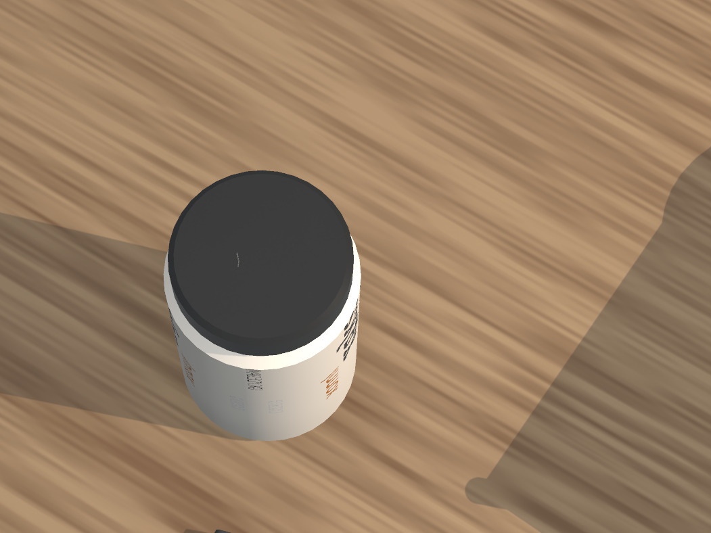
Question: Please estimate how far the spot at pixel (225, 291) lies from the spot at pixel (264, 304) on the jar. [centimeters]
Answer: Approx. 1.3 centimetres.

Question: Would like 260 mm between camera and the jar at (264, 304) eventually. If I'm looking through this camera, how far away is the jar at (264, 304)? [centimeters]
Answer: Approx. 66.2 centimetres.

